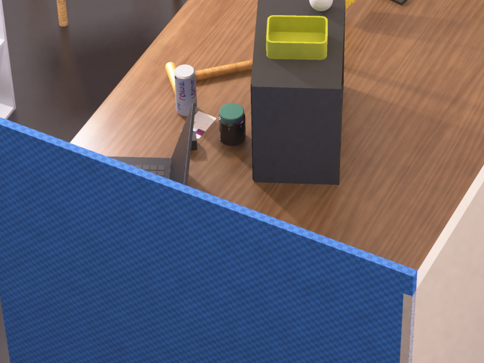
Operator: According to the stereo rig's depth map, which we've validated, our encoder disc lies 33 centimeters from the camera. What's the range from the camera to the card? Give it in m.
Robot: The range from the camera to the card is 5.24 m.
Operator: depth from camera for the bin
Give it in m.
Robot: The bin has a depth from the camera of 4.98 m.
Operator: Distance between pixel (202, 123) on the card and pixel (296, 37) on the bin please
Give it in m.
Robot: In the real scene, pixel (202, 123) on the card and pixel (296, 37) on the bin are separated by 0.4 m, point to point.
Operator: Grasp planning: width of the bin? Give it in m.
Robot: The true width of the bin is 0.14 m.
